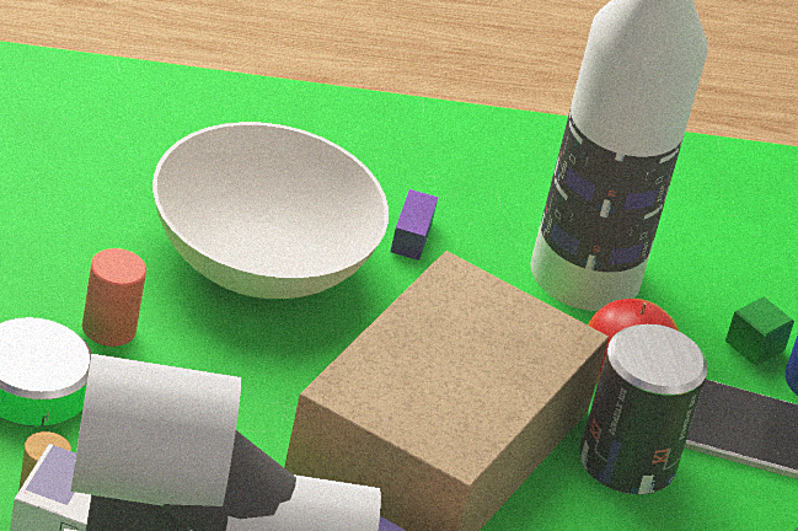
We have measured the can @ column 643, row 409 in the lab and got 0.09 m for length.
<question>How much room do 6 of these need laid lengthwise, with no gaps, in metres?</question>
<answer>0.54 m</answer>
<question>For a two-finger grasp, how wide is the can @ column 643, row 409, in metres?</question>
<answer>0.05 m</answer>
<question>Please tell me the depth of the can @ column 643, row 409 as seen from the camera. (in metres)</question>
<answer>1.96 m</answer>
